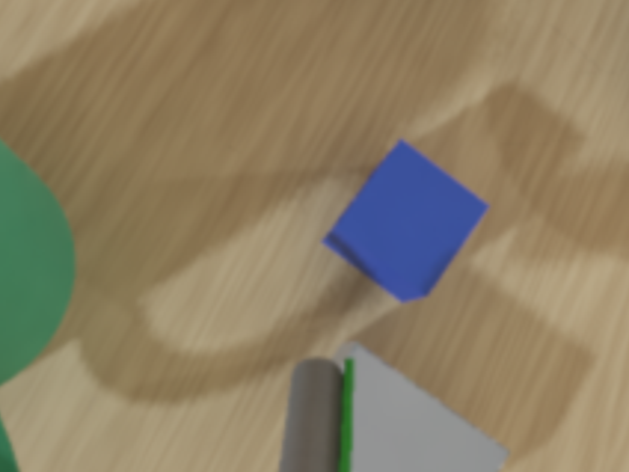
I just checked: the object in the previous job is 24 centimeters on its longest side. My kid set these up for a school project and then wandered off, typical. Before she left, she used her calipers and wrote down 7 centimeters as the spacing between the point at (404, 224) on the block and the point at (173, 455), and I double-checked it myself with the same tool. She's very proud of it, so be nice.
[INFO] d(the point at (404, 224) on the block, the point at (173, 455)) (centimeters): 7
